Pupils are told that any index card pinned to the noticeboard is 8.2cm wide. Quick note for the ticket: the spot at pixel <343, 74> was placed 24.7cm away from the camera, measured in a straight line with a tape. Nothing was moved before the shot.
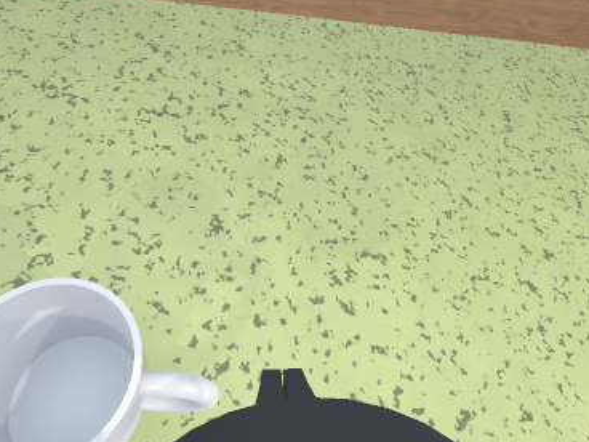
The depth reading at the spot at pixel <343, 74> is 24.7cm.
